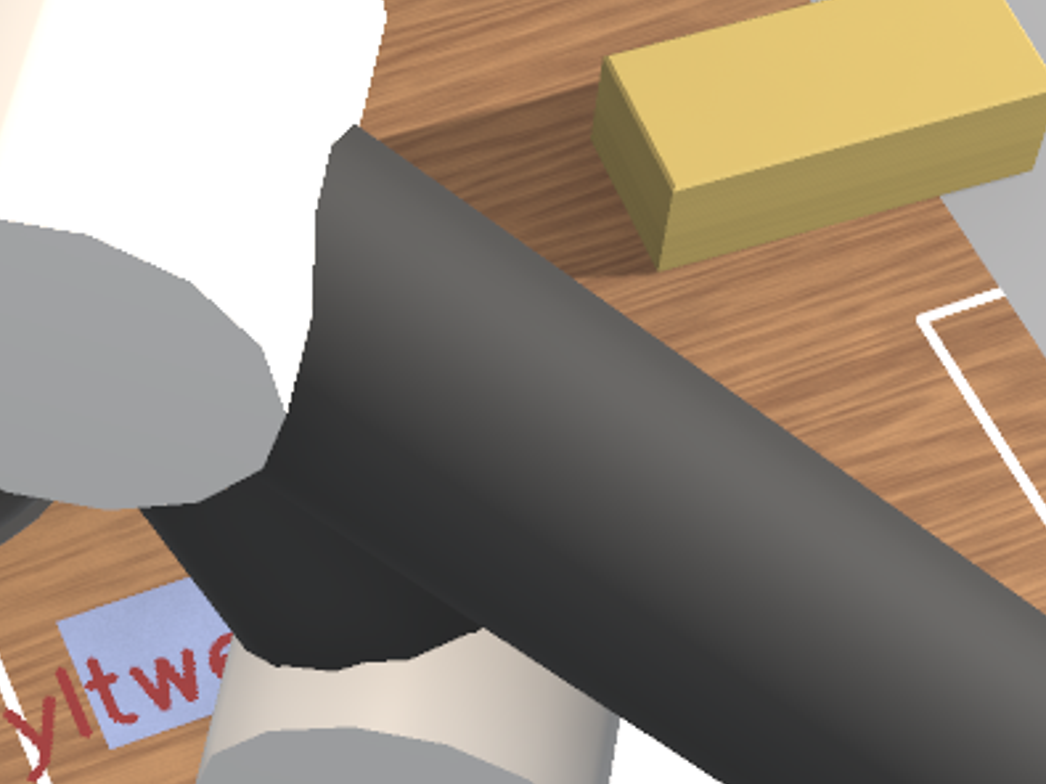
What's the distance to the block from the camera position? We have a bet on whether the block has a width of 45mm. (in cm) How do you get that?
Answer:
Actual span ≈ 5.3 cm
Edge pixels: (797, 10), (853, 219)
Apparent span = √((853 − 797)² + (219 − 10)²) = 216 px
Focal length ≈ 3200 px
Distance from the camera = focal length × actual span ÷ apparent span = 3200 × 5.3 ÷ 216 = 78.5 cm
